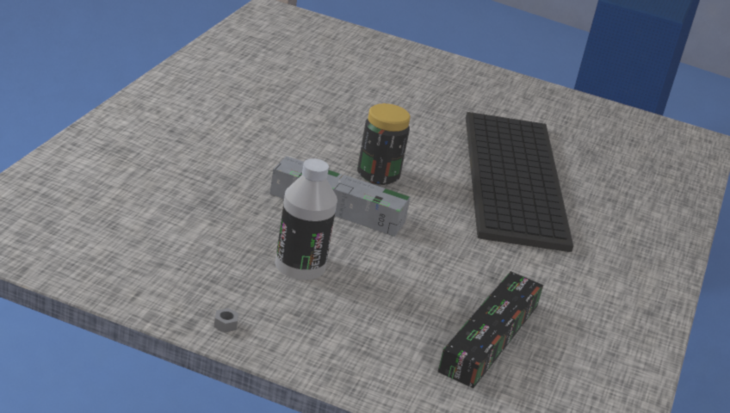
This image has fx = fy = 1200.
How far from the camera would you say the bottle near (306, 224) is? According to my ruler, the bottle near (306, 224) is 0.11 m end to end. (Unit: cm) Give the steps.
Real size ~ 11.0 cm (given)
Opposite edges: (297, 278), (317, 159)
Apparent size = sqrt((317 - 297)**2 + (278 - 159)**2) = 121 px
Distance from the camera = focal length * real size / apparent size = 1200 * 11.0 / 121 = 109.1 cm
